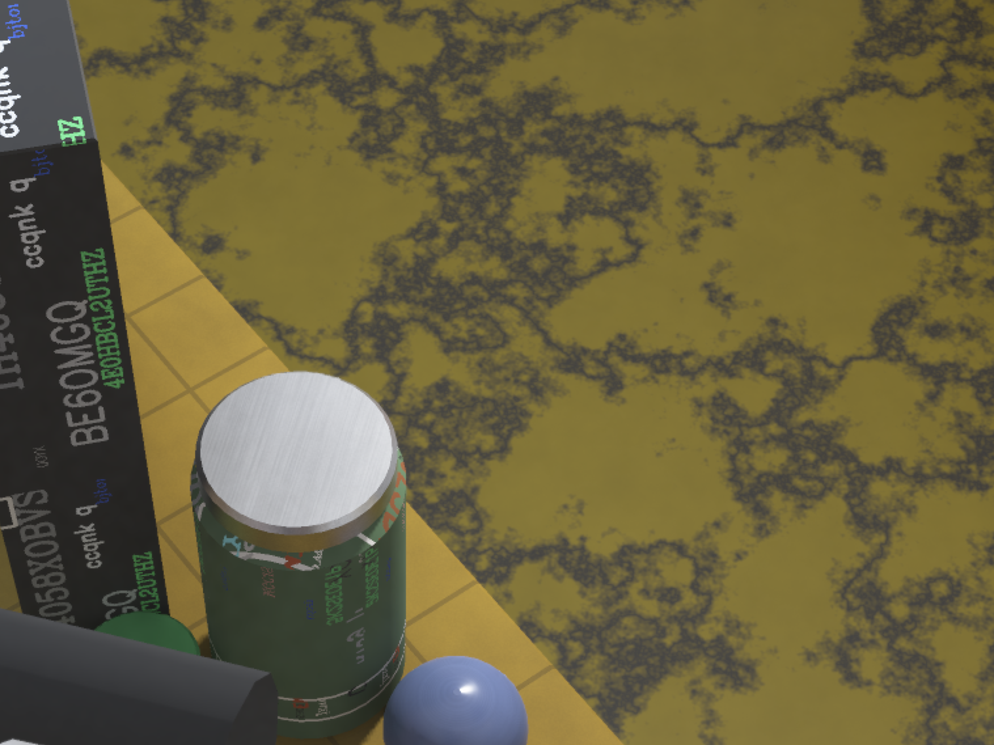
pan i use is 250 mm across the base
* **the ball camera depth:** 883 mm.
